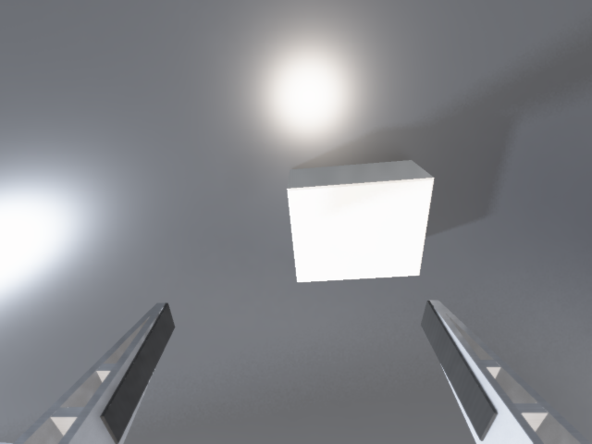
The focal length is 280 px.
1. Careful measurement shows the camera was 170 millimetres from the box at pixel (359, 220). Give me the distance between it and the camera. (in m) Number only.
0.17
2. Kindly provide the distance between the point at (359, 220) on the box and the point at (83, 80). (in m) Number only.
0.19
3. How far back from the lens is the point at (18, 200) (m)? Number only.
0.21
